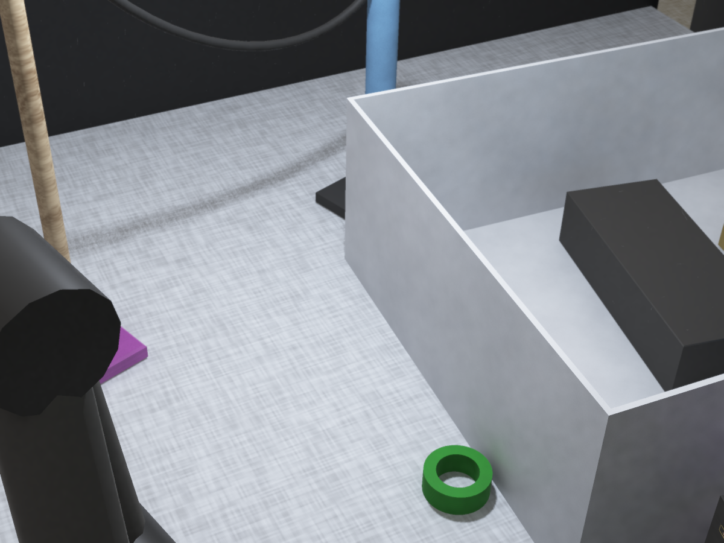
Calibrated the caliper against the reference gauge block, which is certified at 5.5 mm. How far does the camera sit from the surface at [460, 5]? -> 1339 mm.
